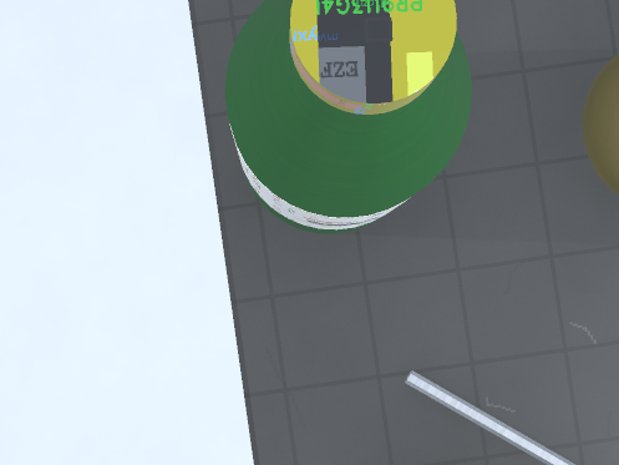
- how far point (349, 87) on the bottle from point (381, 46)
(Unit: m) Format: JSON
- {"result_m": 0.009}
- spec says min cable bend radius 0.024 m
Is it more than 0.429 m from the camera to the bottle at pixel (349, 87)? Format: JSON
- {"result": false}
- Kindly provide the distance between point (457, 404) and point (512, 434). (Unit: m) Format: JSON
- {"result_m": 0.021}
